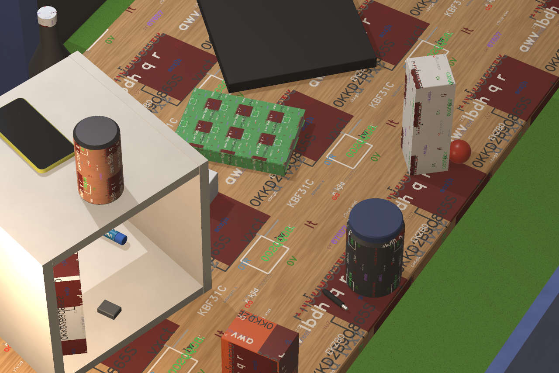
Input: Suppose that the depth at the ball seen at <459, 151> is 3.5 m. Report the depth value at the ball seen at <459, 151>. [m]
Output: 3.5 m.
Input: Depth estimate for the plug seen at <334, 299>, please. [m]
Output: About 3.32 m.
